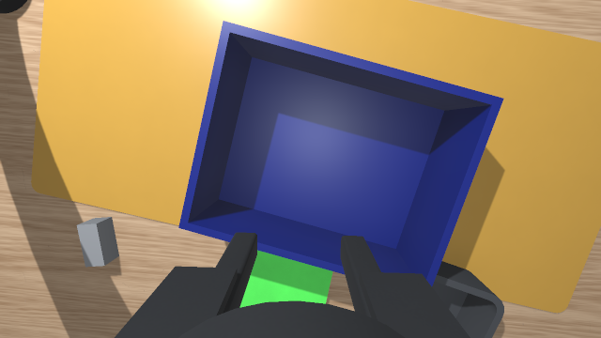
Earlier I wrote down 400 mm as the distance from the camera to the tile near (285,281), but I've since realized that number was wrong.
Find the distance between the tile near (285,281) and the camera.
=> About 351 mm
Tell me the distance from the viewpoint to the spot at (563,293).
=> About 343 mm
